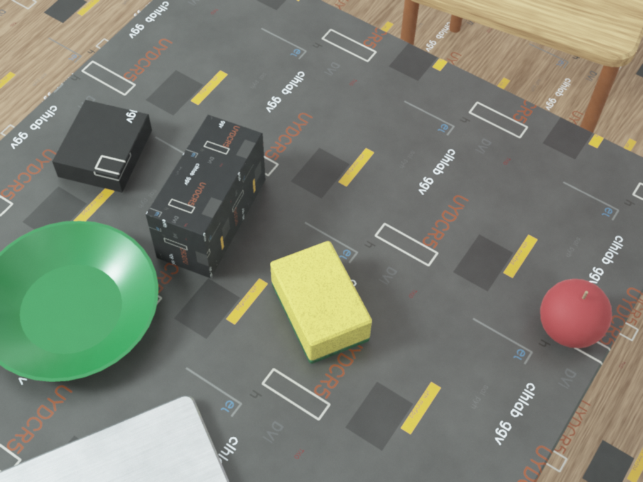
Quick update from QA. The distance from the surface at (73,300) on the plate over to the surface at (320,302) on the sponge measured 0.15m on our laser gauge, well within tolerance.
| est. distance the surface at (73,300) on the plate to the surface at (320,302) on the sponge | 0.15m |
